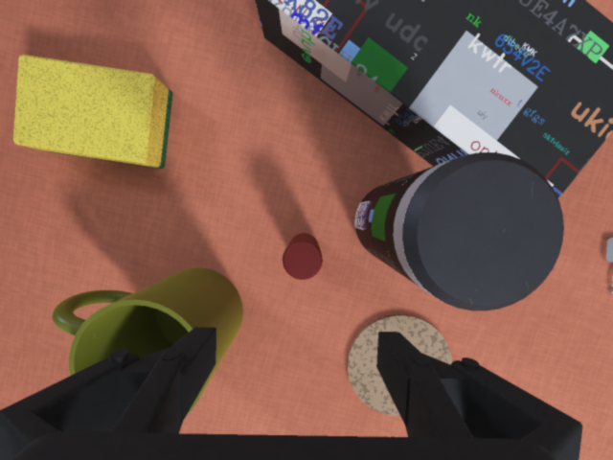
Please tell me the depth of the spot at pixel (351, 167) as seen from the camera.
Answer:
It's roughly 22.3 cm from the lens.
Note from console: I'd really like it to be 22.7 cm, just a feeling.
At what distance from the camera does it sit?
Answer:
About 22.3 cm.
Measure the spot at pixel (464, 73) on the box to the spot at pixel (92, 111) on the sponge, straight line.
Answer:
Just about 26.1 cm.
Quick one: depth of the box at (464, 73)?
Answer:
Its depth is about 16.8 cm.
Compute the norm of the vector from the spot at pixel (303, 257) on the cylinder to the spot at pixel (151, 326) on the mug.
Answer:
Just about 15.2 cm.
